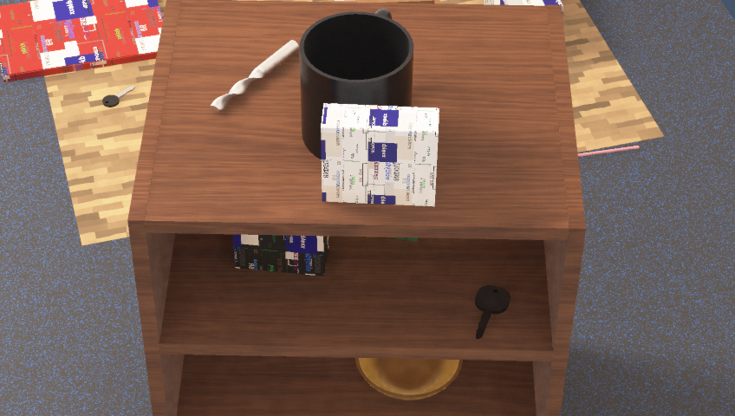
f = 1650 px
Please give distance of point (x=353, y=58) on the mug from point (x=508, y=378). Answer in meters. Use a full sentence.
The distance from point (x=353, y=58) on the mug to point (x=508, y=378) is 0.339 m.
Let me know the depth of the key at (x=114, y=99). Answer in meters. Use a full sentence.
The key at (x=114, y=99) is at a depth of 1.914 m.
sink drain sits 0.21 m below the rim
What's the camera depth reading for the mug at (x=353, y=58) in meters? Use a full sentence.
The z-distance from the camera to the mug at (x=353, y=58) is 1.258 m.
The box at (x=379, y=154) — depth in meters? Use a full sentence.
The depth of the box at (x=379, y=154) is 1.166 m.
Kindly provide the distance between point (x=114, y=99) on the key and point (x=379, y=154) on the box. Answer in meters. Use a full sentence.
The direct distance between point (x=114, y=99) on the key and point (x=379, y=154) on the box works out to 0.811 m.
